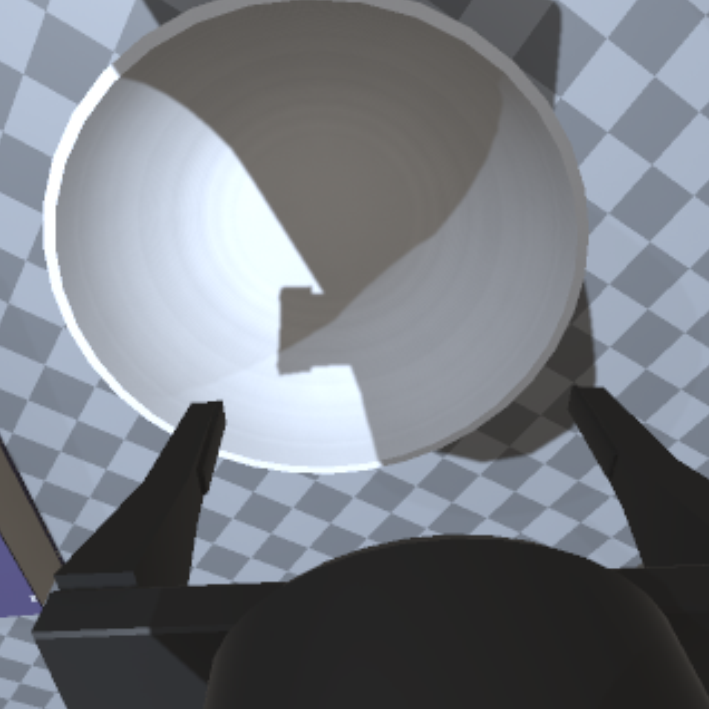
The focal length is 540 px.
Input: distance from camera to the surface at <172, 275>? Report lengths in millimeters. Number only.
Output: 178
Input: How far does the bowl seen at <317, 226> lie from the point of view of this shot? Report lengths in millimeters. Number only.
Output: 182
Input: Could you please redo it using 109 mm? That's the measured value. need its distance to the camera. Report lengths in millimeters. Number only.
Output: 109
